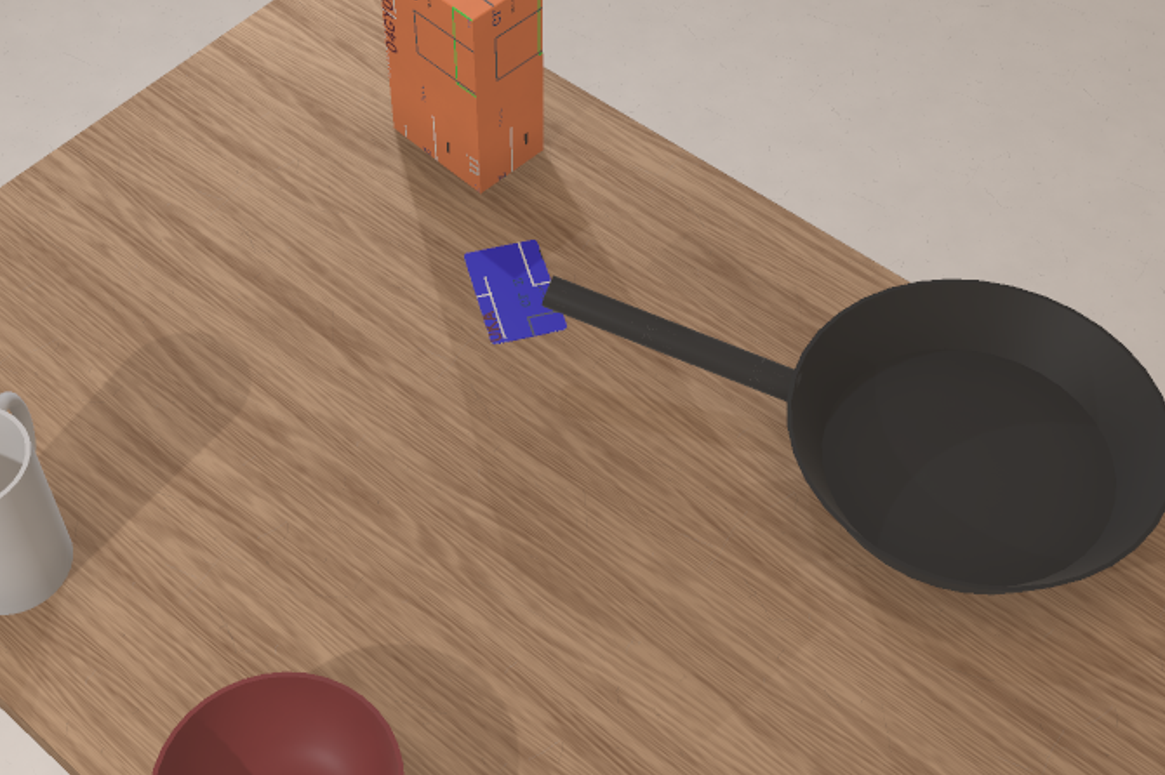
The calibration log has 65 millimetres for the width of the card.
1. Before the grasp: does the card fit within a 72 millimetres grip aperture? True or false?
true
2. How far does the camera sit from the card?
roughly 1495 millimetres
